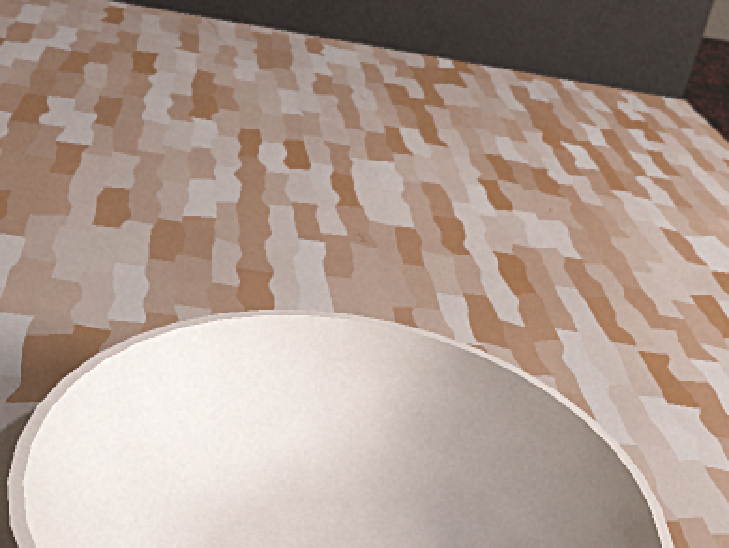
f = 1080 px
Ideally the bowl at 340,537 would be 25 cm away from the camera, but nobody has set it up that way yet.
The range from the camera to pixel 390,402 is 30.9 cm.
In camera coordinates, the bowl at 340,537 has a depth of 27.7 cm.
